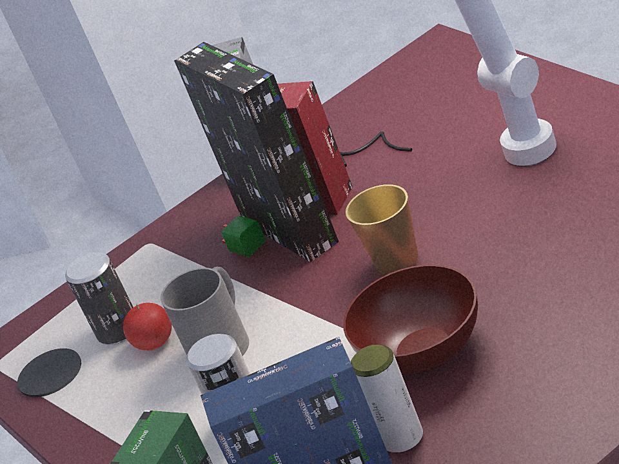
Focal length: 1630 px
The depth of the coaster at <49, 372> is 2.29 metres.
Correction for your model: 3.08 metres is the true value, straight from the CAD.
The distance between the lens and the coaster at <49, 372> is 3.08 metres.
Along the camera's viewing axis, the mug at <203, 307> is 2.85 metres out.
